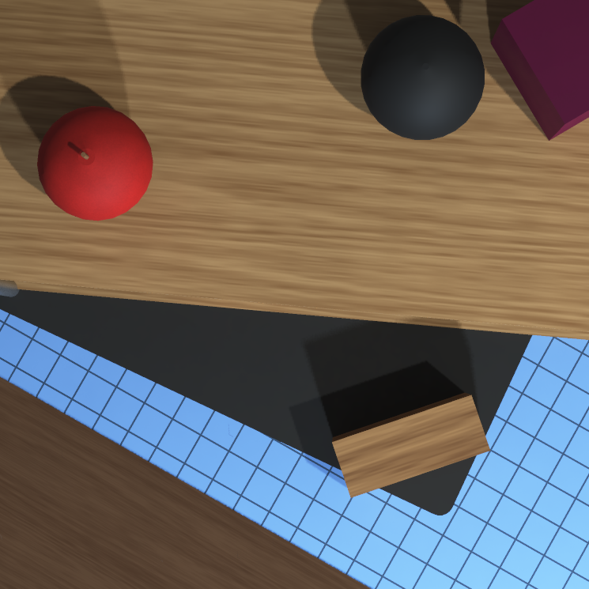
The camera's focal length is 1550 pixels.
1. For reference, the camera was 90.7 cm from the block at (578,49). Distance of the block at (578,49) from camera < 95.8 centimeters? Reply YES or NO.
YES
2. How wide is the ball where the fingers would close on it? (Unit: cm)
7.3 centimeters
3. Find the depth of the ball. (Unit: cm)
90.3 centimeters
